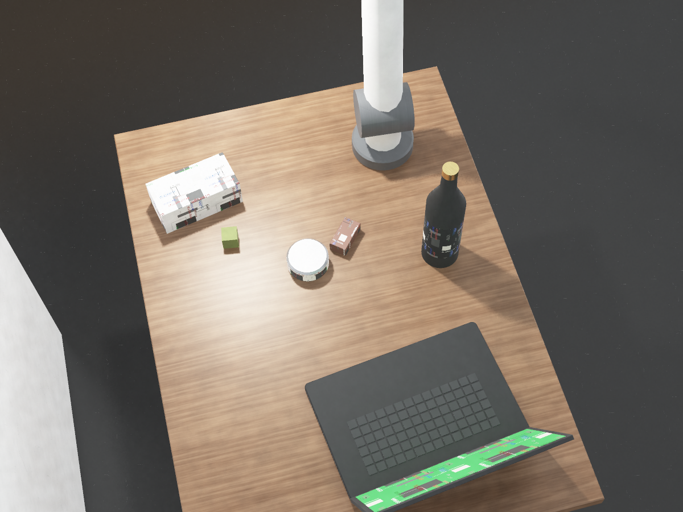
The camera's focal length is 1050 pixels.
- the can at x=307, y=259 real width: 0.08 meters
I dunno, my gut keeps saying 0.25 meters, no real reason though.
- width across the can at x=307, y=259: 0.08 meters
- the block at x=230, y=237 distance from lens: 2.14 meters
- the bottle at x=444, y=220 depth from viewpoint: 1.98 meters
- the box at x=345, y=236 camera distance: 2.15 meters
